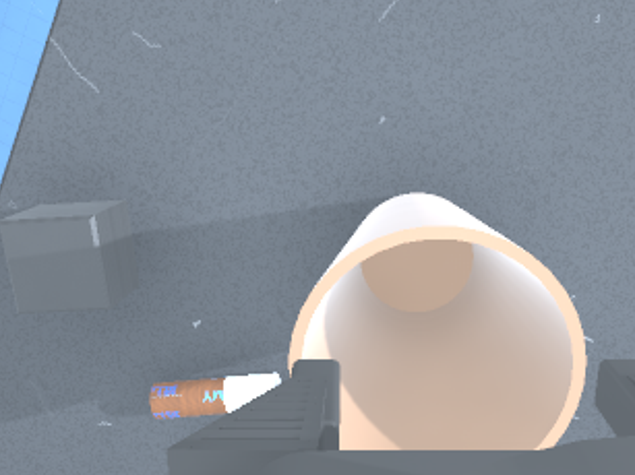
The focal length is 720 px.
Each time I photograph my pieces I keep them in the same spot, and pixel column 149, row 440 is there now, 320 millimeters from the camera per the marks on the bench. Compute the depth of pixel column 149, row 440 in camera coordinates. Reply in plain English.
Depth: 320 millimeters.
